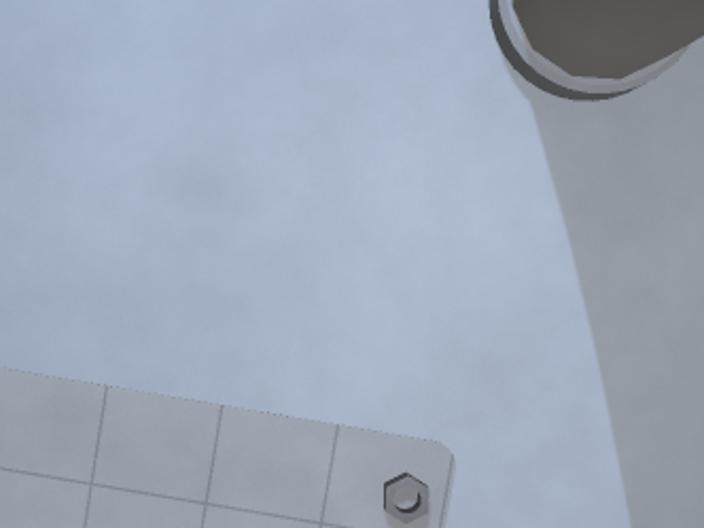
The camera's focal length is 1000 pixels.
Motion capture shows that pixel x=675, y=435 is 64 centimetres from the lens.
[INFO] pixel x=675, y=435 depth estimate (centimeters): 64
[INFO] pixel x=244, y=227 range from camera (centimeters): 62.4
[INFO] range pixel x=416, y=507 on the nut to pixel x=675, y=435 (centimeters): 16.7
